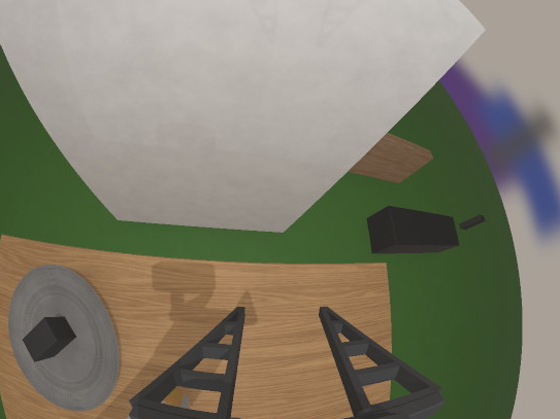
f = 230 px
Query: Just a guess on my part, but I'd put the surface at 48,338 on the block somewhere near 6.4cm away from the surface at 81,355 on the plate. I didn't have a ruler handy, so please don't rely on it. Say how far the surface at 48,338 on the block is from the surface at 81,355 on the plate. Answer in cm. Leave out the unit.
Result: 6.9
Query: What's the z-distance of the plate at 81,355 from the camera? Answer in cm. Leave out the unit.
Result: 19.7
